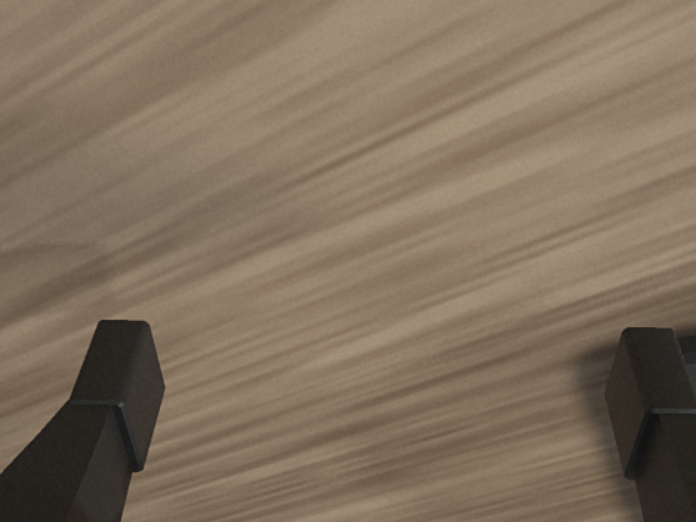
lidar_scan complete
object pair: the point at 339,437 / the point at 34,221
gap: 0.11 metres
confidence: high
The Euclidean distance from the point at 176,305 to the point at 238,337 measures 0.02 metres.
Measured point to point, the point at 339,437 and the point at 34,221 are 0.11 metres apart.
